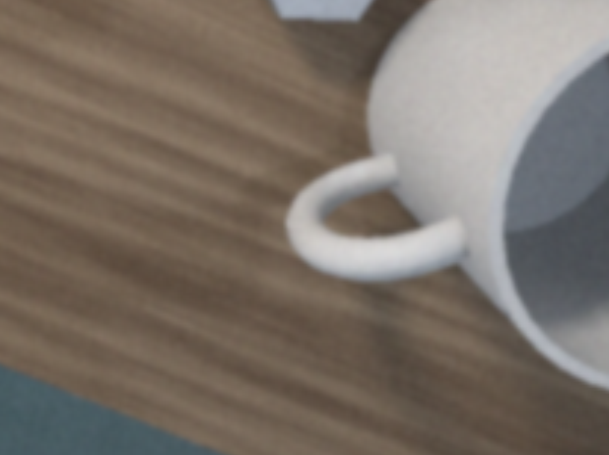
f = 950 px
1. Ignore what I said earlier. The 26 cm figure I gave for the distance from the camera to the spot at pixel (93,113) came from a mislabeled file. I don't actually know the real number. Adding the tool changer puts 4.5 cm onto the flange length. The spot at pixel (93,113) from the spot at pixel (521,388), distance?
17.7 cm.
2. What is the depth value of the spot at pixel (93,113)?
29.6 cm.
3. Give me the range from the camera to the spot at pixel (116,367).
32.5 cm.
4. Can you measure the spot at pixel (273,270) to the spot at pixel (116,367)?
6.4 cm.
